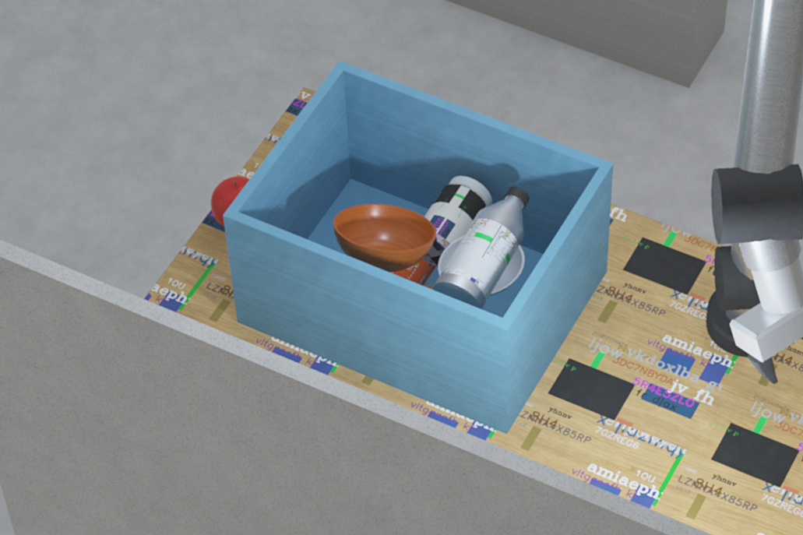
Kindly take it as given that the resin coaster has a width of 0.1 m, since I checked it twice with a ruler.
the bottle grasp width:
0.06 m.
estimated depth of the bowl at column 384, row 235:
3.21 m.
